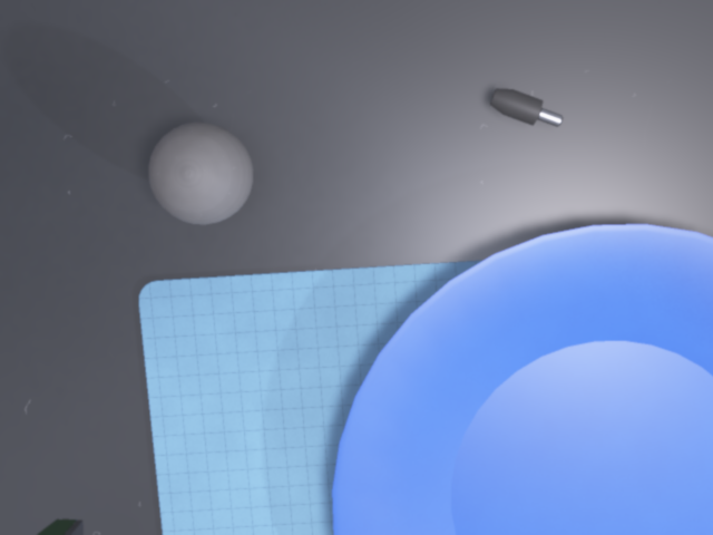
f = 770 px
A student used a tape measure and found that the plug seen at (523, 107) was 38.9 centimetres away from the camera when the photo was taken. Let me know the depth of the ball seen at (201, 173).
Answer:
36.6 centimetres.
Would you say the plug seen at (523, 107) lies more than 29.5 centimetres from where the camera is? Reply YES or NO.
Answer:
YES
